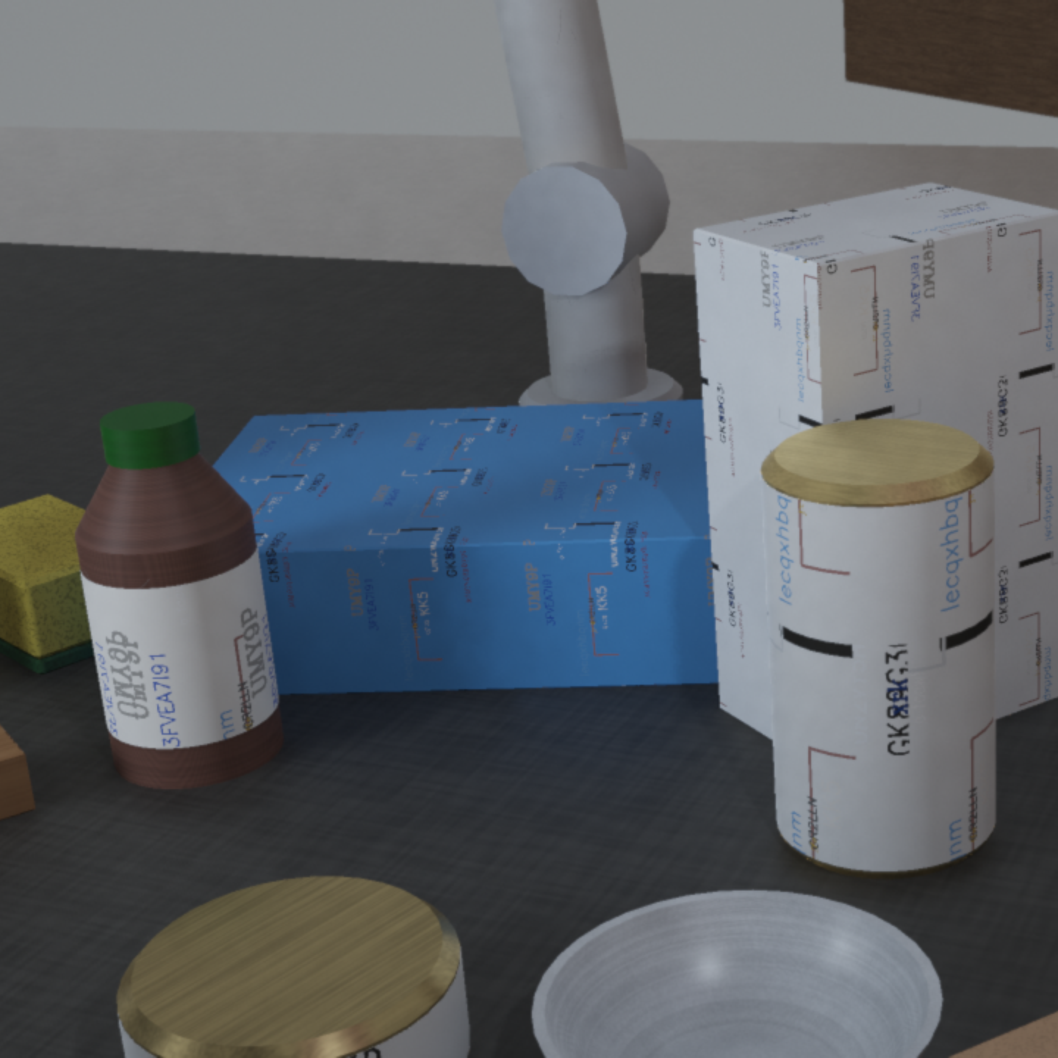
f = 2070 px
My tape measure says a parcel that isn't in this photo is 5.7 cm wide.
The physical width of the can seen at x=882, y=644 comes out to 6.4 cm.
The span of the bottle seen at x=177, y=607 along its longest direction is 12.6 cm.
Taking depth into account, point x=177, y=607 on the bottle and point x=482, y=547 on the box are 11.1 cm apart.
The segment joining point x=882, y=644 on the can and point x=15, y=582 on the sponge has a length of 36 cm.
